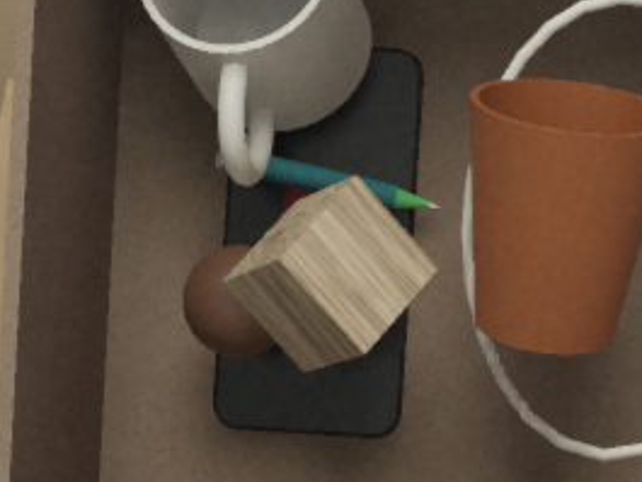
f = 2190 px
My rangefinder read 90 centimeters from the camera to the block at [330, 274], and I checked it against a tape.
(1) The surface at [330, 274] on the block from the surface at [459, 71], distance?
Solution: roughly 17.4 centimeters
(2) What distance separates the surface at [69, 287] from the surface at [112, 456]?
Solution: roughly 12.3 centimeters
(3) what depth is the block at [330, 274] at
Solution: 90 centimeters
